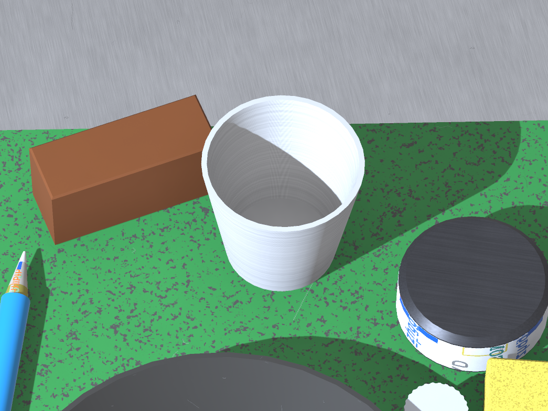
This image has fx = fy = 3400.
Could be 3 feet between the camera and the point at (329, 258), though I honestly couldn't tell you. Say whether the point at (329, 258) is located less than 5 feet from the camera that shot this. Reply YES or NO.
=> NO
